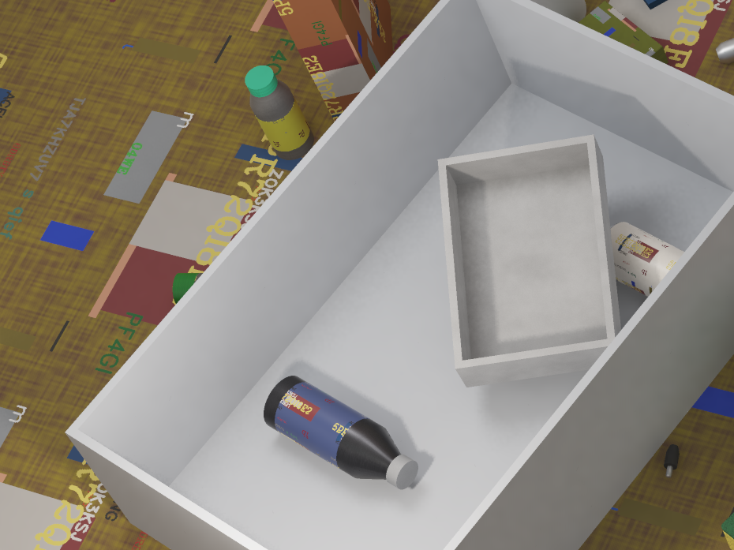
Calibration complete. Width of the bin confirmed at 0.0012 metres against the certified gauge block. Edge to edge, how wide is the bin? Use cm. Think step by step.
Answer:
0.0012 metres can't be right, so I'll go by the picture.
Depth ≈ 292.4 cm
Edge pixels: (447, 269), (612, 252)
Apparent span = sqrt((612 - 447)^2 + (269 - 252)^2) = 166 px
Focal length ≈ 3150 px
Real span = depth * apparent span / focal length = 292.4 * 166 / 3150 = 15.4 cm
